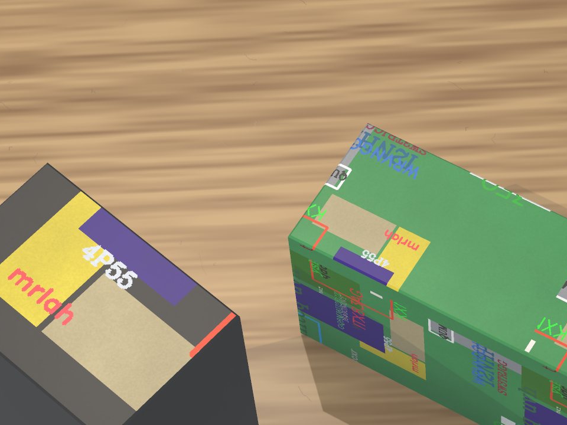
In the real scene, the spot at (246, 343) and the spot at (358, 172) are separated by 9.4 cm, point to point.
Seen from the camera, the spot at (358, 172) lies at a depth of 96.8 cm.
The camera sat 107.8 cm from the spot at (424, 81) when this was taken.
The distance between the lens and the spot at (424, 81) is 107.8 cm.
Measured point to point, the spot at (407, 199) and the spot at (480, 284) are 4.5 cm apart.
